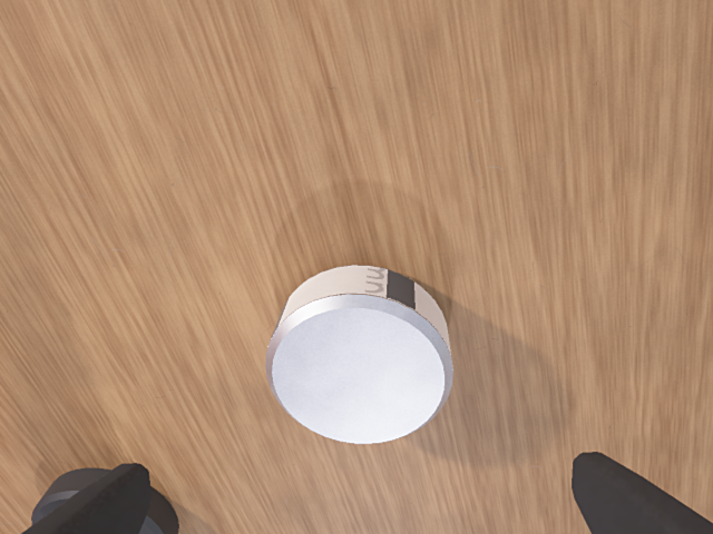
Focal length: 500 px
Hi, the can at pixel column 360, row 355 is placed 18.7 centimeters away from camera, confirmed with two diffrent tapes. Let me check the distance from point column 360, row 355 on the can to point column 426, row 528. 14.9 centimeters
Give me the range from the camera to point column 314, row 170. 18.7 centimeters
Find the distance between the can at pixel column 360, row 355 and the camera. 18.7 centimeters
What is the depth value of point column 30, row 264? 21.6 centimeters
